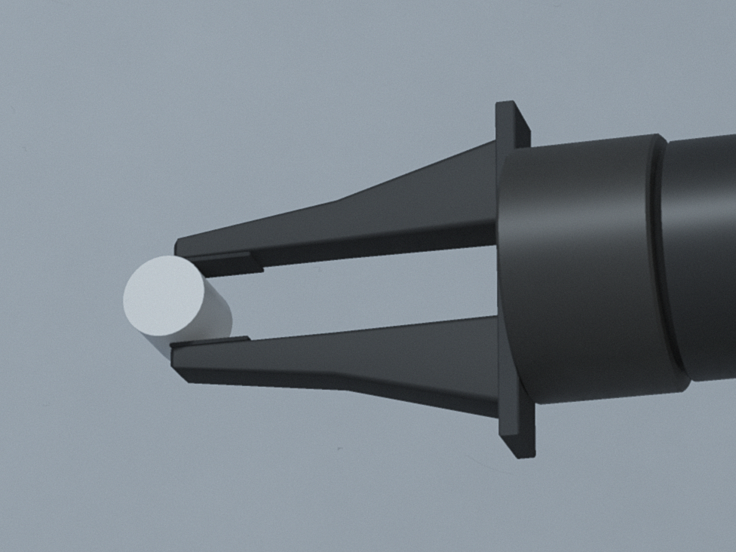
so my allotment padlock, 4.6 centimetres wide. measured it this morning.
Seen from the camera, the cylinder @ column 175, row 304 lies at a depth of 87.6 centimetres.
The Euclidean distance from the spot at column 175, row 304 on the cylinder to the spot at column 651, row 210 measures 14.7 centimetres.
